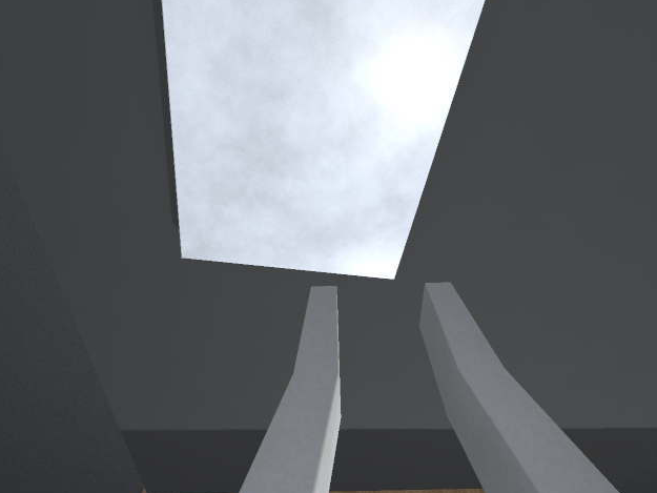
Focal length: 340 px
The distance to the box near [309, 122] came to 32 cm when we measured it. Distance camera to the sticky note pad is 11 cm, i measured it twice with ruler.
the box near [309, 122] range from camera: 32 cm
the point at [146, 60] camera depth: 31 cm
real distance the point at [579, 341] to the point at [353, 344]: 37 cm
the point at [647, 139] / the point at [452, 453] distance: 66 cm
